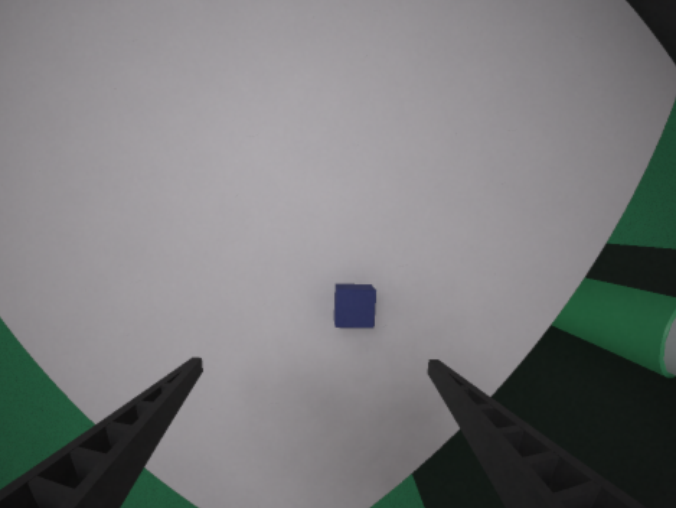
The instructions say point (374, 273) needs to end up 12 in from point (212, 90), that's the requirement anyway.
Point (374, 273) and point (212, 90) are 7.5 in apart.
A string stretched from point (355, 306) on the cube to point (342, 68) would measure 7.1 in.
